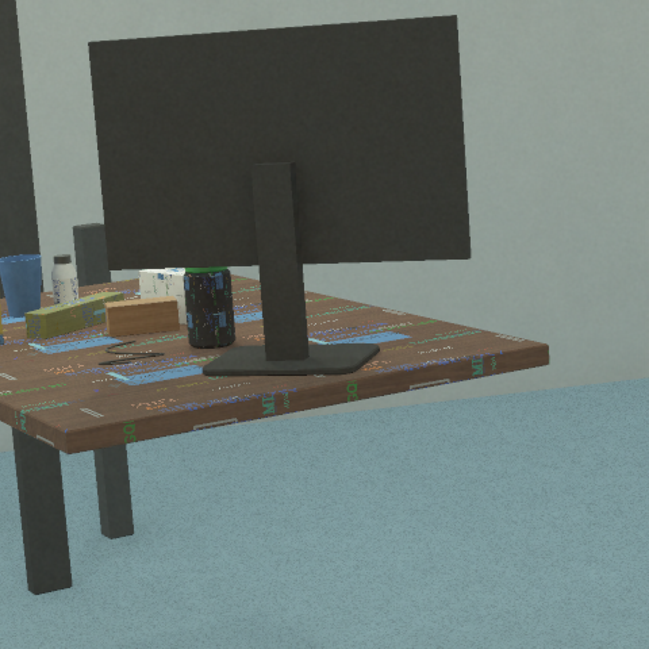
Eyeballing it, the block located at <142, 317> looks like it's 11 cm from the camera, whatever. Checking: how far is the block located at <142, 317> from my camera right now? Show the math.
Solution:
Real span: about 10.9 cm
Endpoints: (107, 320), (177, 312)
Span in the image = sqrt((177 - 107)^2 + (320 - 312)^2) = 70 px
Focal length: about 1960 px
Depth = focal length * real span / span in the image = 1960 * 10.9 / 70 = 305.2 cm
